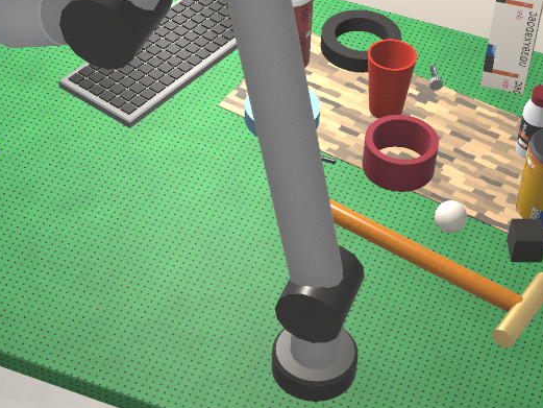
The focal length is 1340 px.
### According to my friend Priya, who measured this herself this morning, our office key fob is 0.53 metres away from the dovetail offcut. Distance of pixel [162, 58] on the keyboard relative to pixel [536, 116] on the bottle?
0.52 metres

